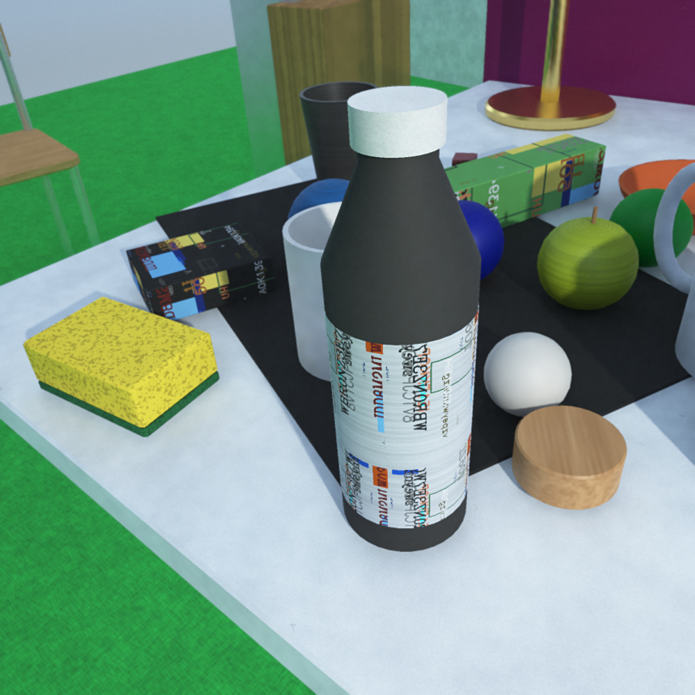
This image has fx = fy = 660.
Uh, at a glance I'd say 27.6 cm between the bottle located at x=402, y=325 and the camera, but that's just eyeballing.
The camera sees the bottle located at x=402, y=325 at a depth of 21.3 cm.
